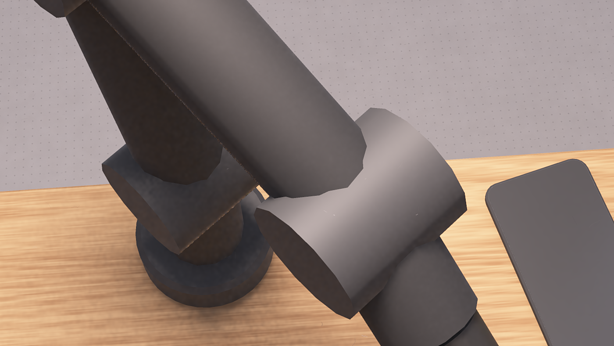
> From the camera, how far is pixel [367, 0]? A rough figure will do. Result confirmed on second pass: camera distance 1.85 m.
1.85 m
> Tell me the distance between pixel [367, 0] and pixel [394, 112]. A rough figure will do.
0.18 m
